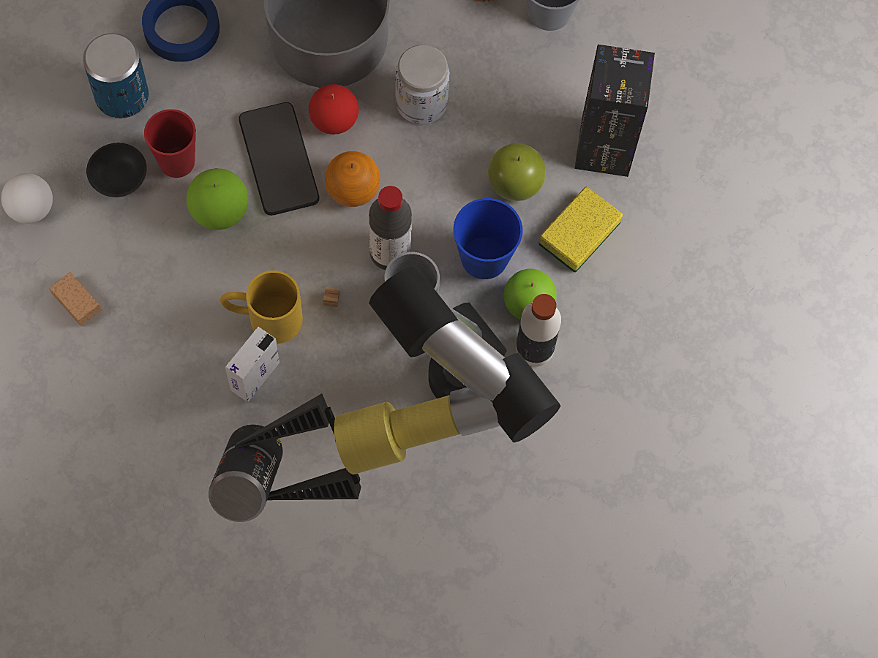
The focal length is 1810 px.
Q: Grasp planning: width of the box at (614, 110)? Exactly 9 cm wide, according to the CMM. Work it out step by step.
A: Real size ≈ 9.0 cm (your figure)
No estimate is needed, so the answer is 9.0 cm.
